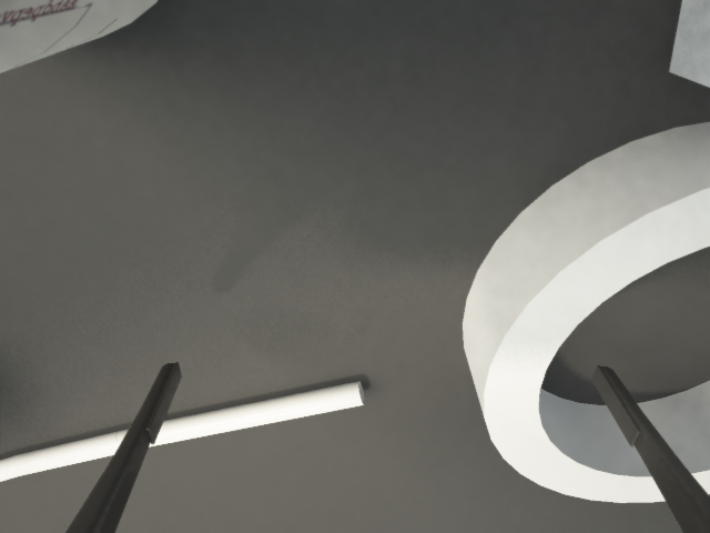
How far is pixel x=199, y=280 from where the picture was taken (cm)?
11.8cm
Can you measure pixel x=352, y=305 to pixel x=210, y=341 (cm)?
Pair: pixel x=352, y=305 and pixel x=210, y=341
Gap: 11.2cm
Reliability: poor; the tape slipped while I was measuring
4.1cm
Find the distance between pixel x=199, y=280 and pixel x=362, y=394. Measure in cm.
5.8cm
